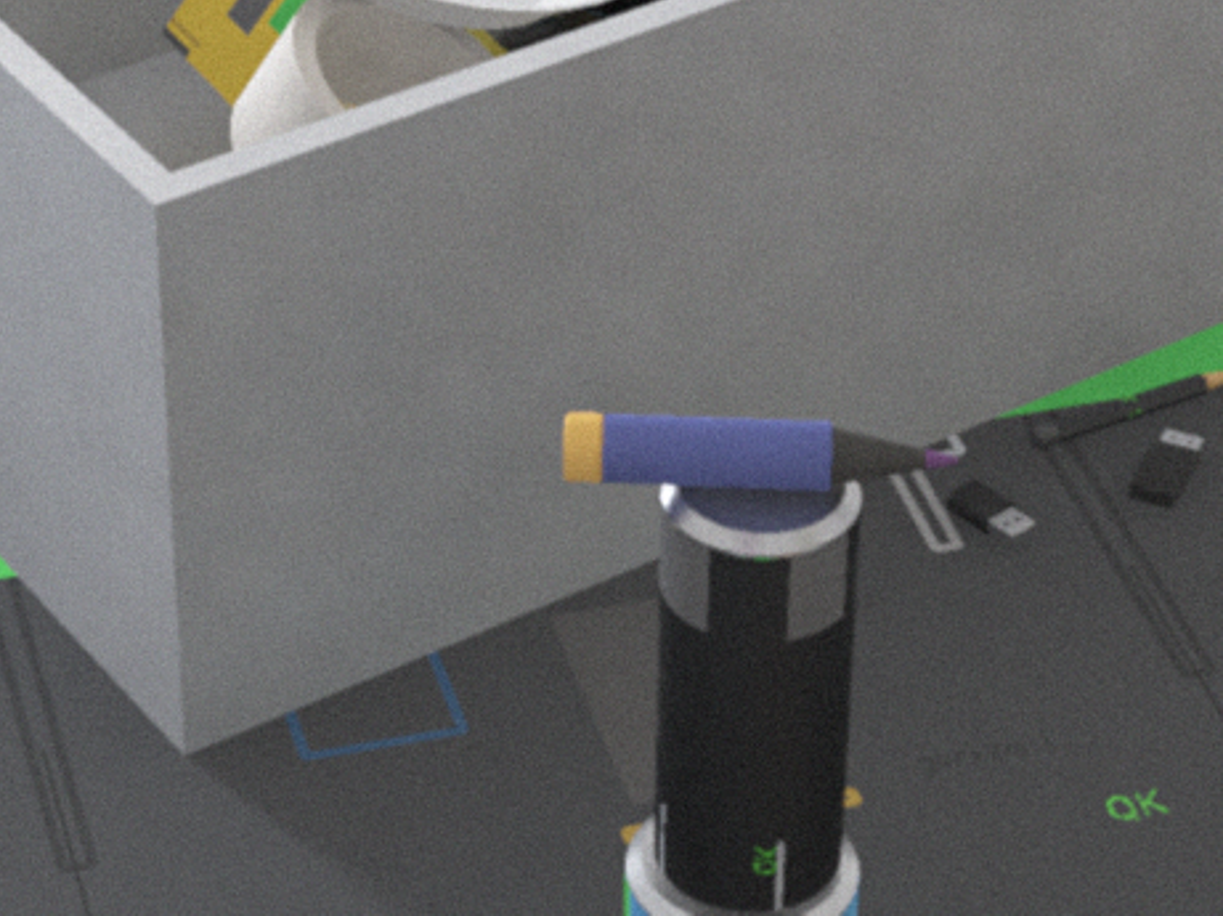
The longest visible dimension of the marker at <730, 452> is 10.4cm.
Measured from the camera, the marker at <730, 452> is 118.8cm away.
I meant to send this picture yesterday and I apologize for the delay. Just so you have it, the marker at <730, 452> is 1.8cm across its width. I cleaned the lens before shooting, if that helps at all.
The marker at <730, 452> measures 1.8cm across.
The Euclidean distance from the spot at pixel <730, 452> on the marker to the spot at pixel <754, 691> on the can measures 7cm.
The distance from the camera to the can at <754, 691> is 124.4cm.
